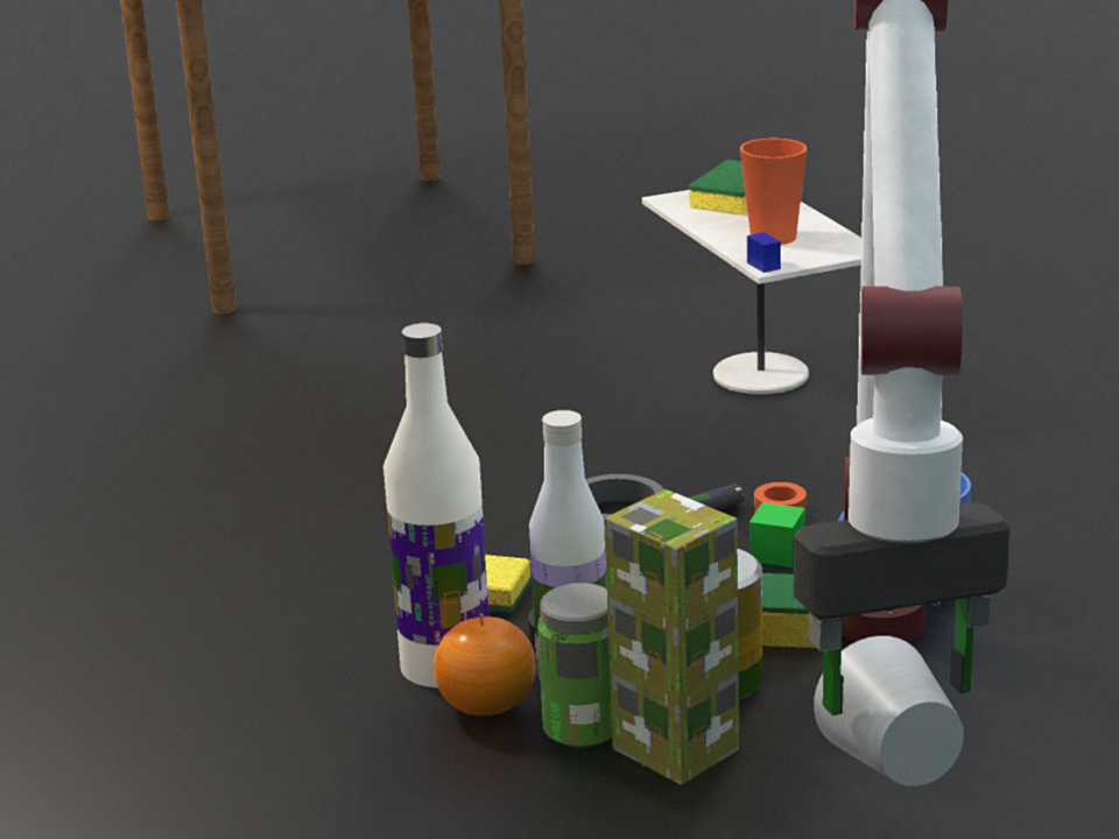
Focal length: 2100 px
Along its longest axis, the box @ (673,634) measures 0.22 m.
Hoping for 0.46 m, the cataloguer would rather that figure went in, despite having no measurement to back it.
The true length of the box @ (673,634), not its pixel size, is 0.22 m.
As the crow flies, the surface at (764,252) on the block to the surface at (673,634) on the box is 0.64 m.
